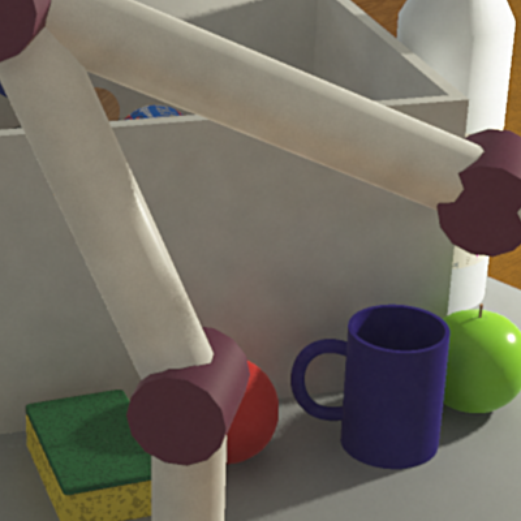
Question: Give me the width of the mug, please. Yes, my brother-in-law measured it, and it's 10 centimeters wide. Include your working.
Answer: True span = 10.0 cm, as given
Answer: 10.0 cm
